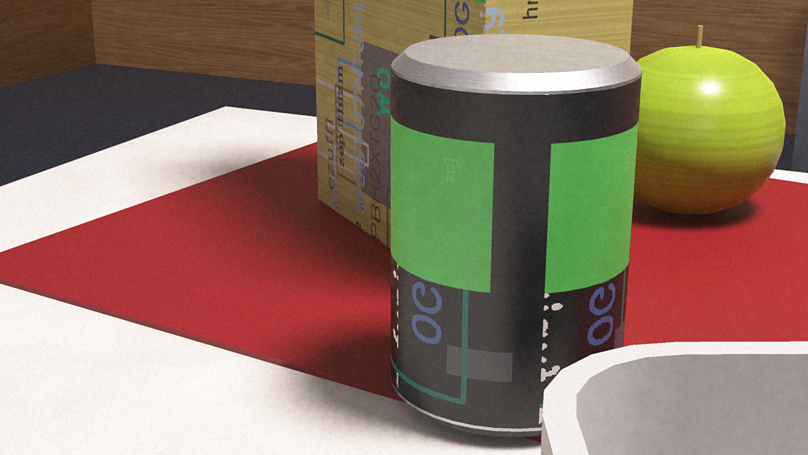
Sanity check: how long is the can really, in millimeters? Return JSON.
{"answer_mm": 124}
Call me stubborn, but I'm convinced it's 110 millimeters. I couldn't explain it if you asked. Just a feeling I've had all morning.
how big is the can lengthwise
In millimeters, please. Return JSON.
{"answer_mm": 124}
